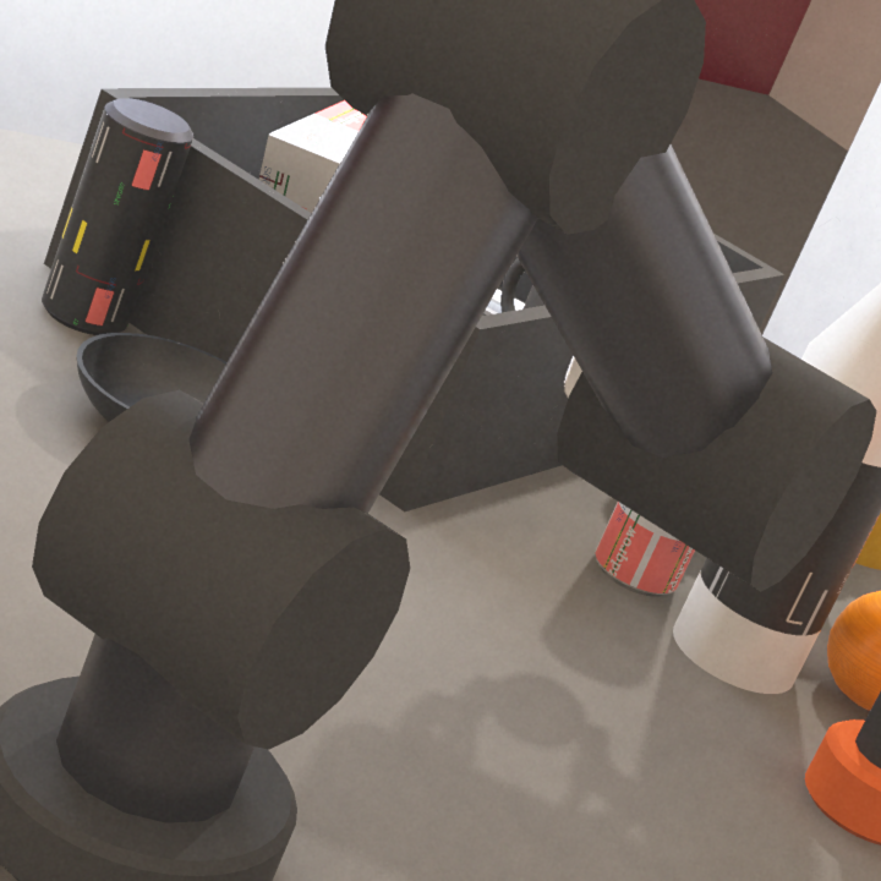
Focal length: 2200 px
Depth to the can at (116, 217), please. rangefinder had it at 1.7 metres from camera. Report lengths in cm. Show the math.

Depth = 170.0 cm (as stated)
No estimate is needed, so the answer is 170.0 cm.
